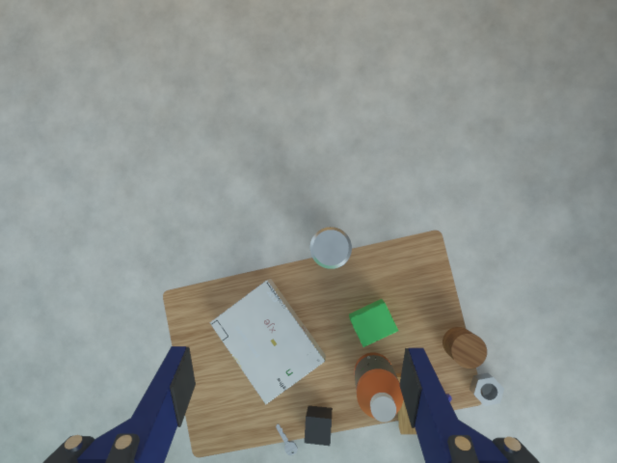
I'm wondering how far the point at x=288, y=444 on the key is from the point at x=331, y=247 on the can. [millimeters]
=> Approximately 343 mm
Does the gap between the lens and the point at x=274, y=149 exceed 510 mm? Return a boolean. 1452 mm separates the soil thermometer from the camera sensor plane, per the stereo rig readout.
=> True
